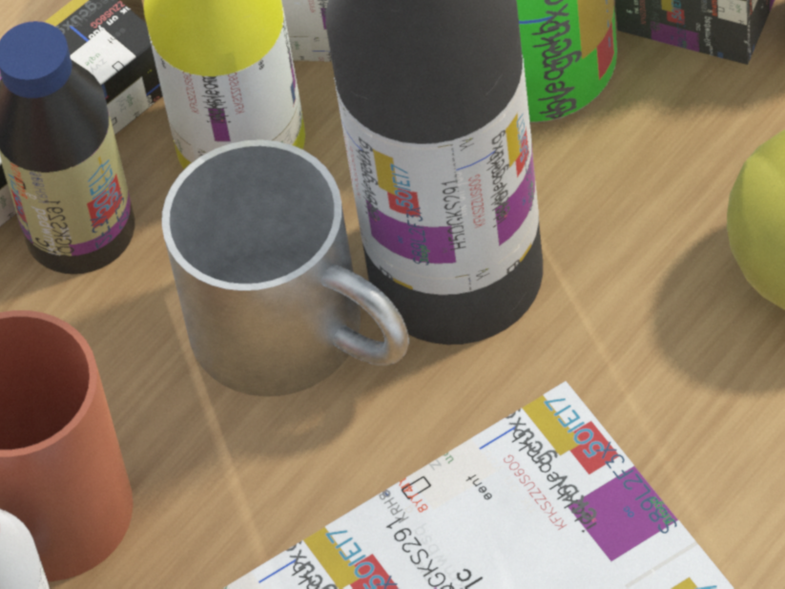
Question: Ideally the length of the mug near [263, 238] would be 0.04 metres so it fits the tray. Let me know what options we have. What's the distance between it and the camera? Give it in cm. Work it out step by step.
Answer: Physical size ~ 10.9 cm
Endpoints: (240, 142), (312, 385)
Size in the image = sqrt((312 - 240)**2 + (385 - 142)**2) = 253 px
Focal length ~ 3960 px
Depth = focal length * physical size / size in the image = 3960 * 10.9 / 253 = 170.6 cm
